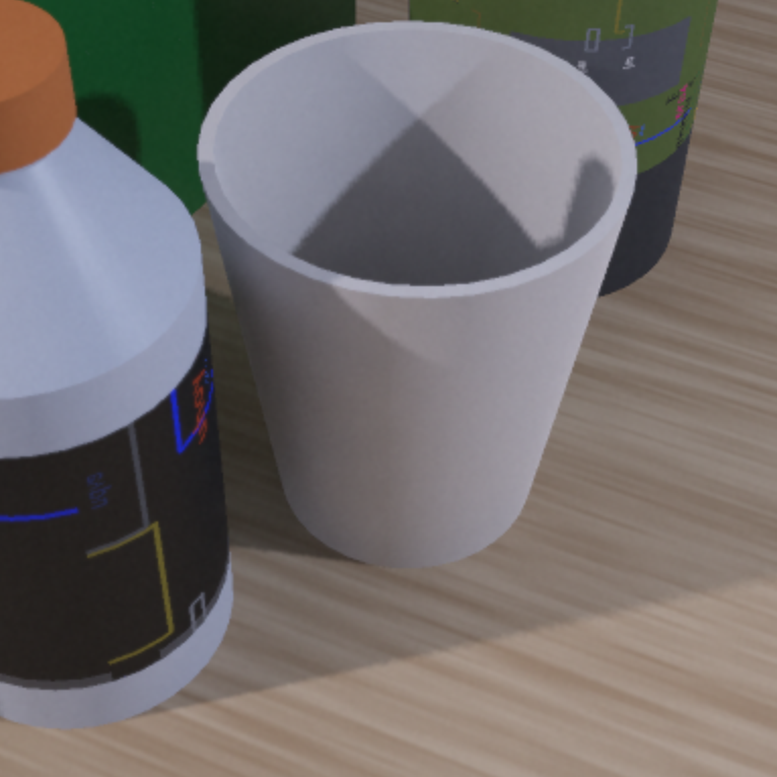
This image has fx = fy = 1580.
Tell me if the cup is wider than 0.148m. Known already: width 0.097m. no
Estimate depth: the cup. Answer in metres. 0.46m
